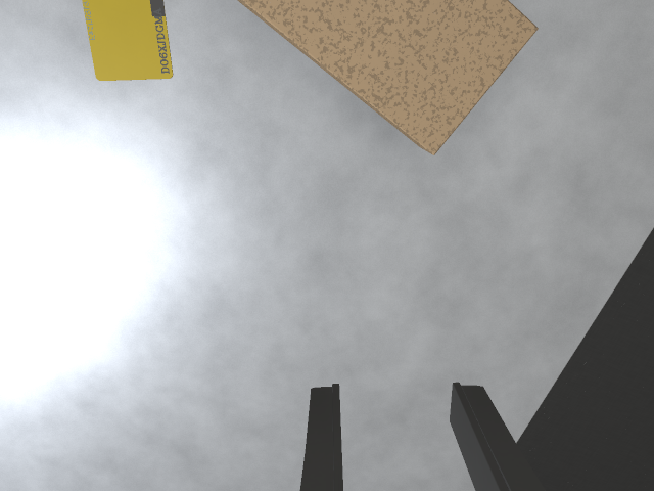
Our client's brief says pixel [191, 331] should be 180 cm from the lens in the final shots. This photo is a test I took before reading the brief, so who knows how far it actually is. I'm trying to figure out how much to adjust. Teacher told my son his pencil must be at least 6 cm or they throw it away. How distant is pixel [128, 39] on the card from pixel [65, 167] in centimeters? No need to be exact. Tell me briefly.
I get 10 cm.
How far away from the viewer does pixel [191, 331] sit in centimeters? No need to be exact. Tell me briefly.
The depth is 38 cm.
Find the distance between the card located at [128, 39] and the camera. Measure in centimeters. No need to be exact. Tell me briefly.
The camera is 31 cm from the card located at [128, 39].
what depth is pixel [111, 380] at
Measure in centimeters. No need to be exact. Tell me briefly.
Around 39 cm.
